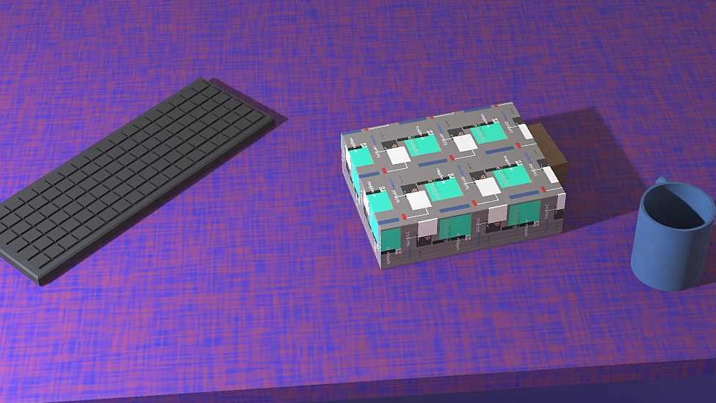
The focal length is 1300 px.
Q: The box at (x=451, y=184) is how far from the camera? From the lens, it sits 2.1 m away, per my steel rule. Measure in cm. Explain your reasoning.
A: Distance from the camera = 210.0 cm, as given
Answer: 210.0 cm
